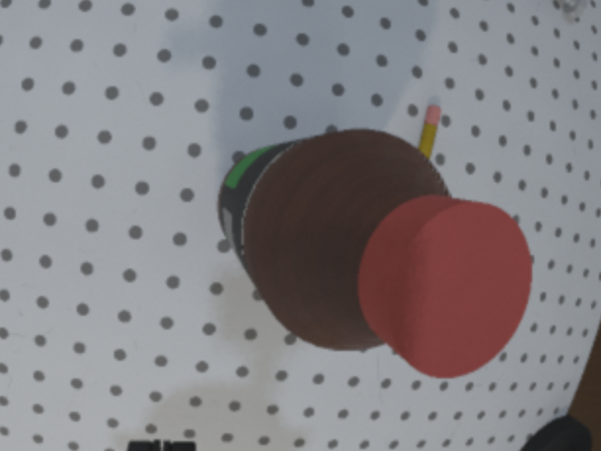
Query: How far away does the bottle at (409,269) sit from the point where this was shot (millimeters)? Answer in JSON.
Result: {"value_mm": 66}
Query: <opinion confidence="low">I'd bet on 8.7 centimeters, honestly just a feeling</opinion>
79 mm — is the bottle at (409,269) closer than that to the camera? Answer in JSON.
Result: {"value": true}
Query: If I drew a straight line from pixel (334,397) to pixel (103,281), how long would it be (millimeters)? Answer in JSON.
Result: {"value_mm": 141}
